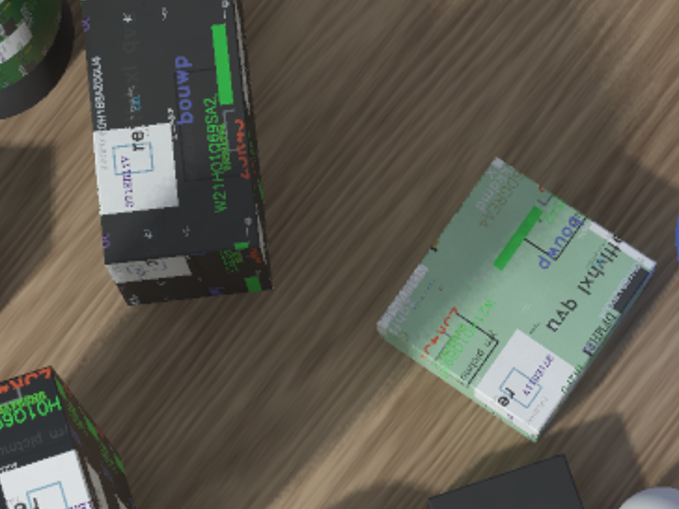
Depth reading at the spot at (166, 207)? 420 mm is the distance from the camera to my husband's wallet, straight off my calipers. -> 1063 mm
